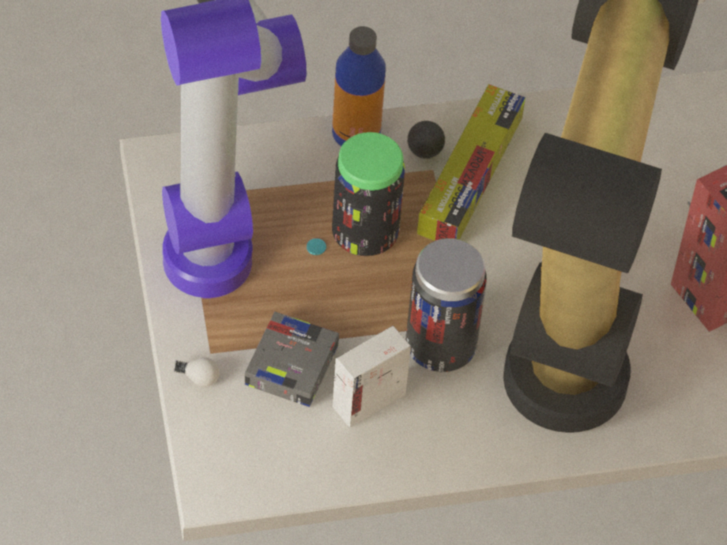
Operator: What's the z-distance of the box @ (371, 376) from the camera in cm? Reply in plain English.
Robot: I'd estimate 265 cm.
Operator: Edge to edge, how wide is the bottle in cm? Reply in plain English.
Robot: About 5 cm.
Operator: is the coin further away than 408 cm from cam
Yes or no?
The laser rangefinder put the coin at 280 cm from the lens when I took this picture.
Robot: no
